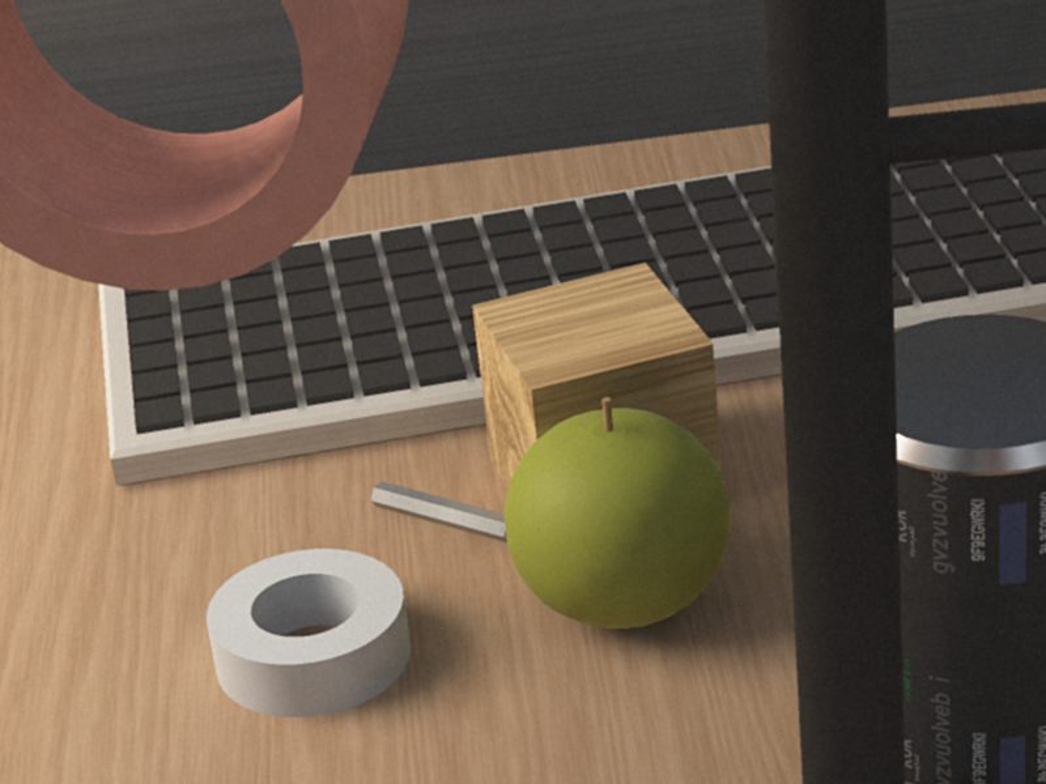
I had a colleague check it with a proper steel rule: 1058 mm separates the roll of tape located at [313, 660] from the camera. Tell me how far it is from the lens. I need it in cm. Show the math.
Distance ≈ 105.8 cm, as given
Answer: 105.8 cm
